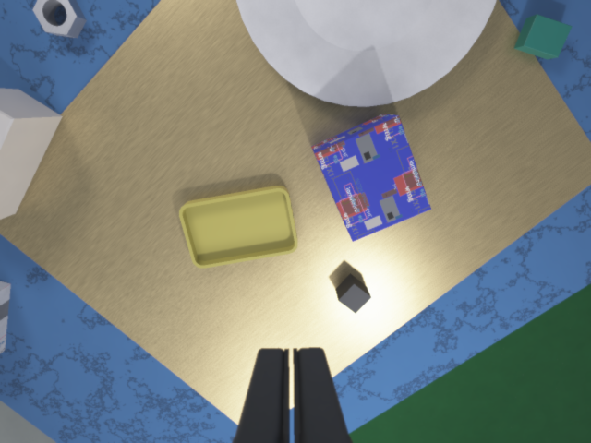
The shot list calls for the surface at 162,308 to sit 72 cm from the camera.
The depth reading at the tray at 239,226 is 39 cm.
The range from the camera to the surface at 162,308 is 42 cm.
